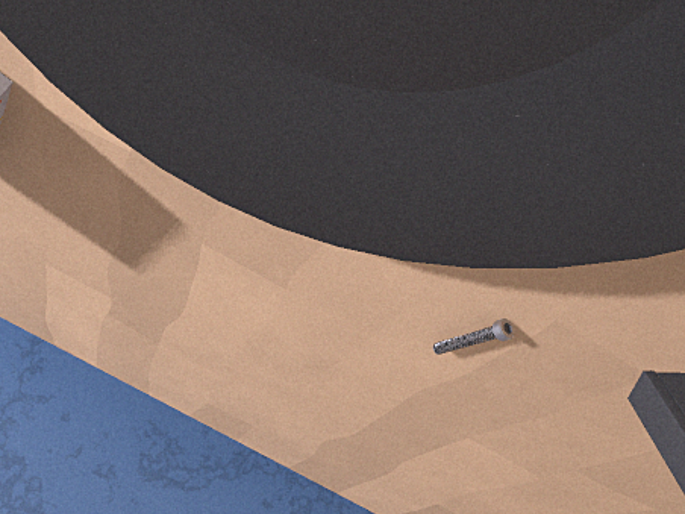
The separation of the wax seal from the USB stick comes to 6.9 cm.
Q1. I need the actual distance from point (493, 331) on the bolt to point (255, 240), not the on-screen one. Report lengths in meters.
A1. 0.096 m

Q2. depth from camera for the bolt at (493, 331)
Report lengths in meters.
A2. Looks like 0.239 m.

